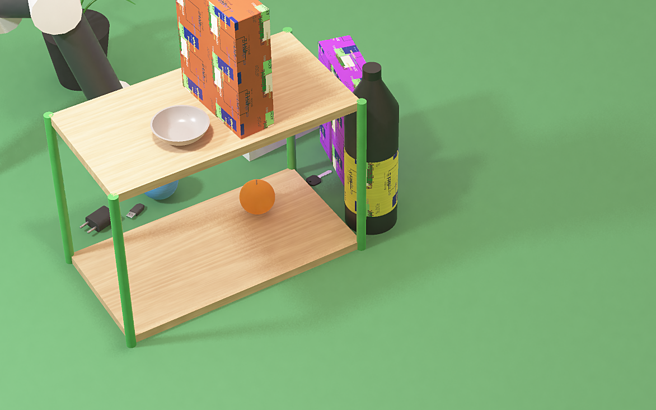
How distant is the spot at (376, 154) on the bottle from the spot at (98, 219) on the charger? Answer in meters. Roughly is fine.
approximately 0.5 m
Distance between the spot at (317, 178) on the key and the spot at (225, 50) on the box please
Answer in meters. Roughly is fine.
approximately 0.5 m
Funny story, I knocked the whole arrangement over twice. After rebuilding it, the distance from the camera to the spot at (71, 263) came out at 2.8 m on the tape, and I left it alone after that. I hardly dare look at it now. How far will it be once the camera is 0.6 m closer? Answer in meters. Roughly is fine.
2.2 m
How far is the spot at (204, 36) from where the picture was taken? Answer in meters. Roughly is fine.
approximately 2.5 m
